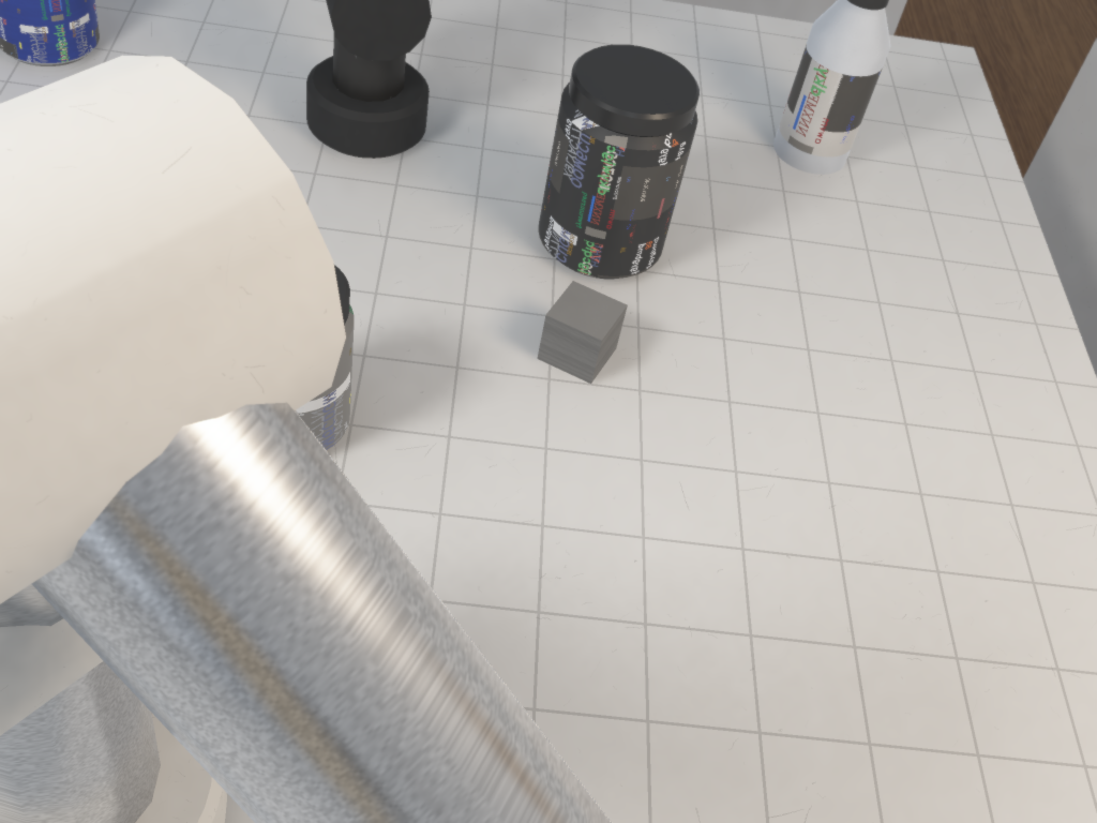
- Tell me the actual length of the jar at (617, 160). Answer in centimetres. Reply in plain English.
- Approximately 13.7 cm.
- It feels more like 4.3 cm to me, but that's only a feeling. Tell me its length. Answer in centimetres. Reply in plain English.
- It comes to about 13.7 cm.
